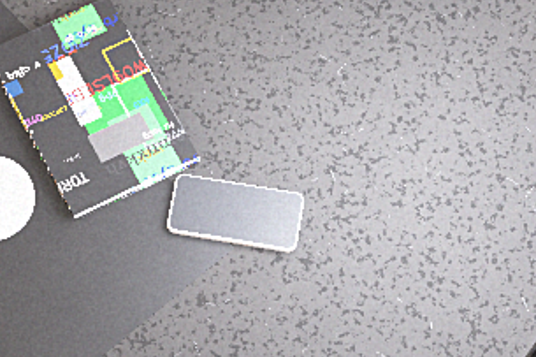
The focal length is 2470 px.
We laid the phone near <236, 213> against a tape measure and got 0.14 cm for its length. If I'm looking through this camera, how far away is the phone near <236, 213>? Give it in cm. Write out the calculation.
0.14 cm can't be right, so I'll go by the picture.
Actual size ≈ 13.8 cm
Edge pixels: (172, 202), (299, 223)
Size in pixels = √((299 − 172)² + (223 − 202)²) = 129 px
Depth = focal length × actual size / size in pixels = 2470 × 13.8 / 129 = 264.2 cm
